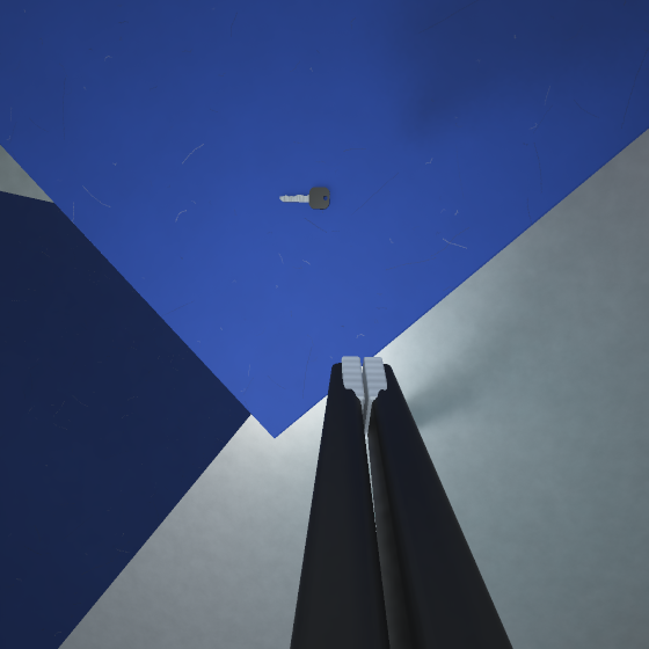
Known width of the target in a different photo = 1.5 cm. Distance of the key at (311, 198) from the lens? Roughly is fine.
Depth: 28 cm.
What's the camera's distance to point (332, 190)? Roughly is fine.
About 28 cm.
